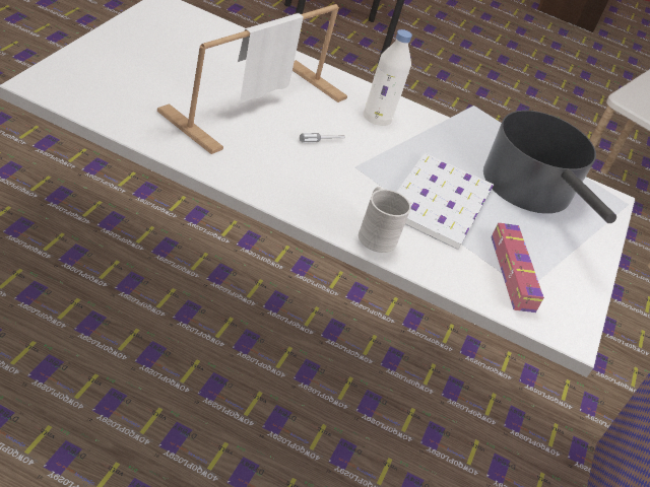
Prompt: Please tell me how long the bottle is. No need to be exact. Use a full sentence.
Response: The longest visible dimension of the bottle is 0.2 m.

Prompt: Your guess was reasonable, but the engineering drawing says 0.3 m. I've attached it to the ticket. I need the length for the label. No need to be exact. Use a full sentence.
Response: The span of the bottle along its longest direction is 0.3 m.

